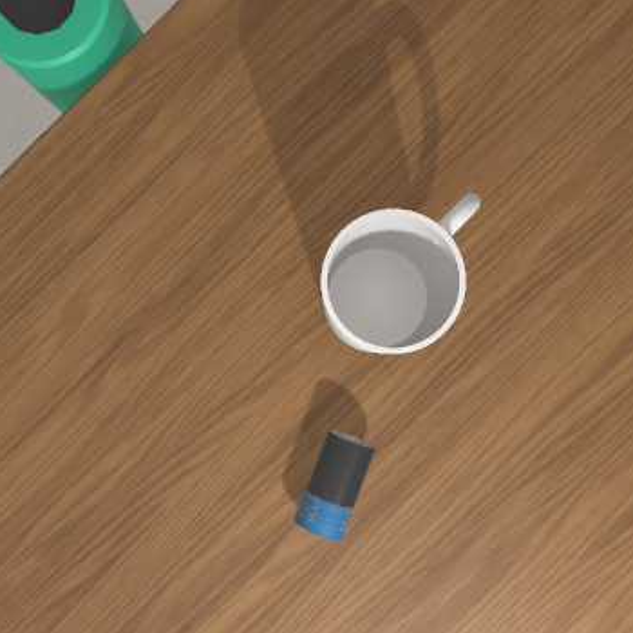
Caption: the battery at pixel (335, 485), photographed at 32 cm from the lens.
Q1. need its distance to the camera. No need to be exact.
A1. Based on your figure, 32 cm.

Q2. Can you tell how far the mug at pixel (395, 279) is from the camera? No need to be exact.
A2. 35 cm from the camera.

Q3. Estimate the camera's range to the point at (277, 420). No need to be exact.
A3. Depth: 35 cm.

